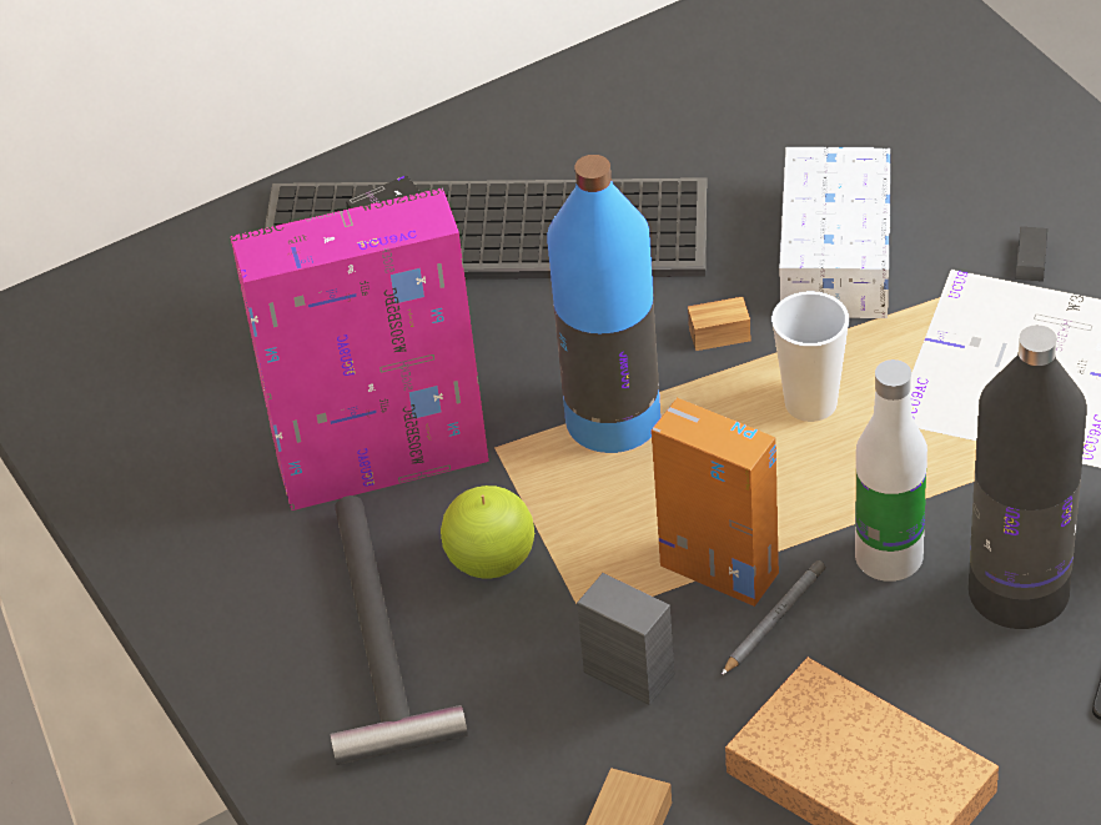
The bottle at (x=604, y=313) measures 9 cm across.
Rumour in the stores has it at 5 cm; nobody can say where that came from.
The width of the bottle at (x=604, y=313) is 9 cm.
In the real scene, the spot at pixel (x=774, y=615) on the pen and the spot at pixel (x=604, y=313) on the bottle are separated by 30 cm, point to point.
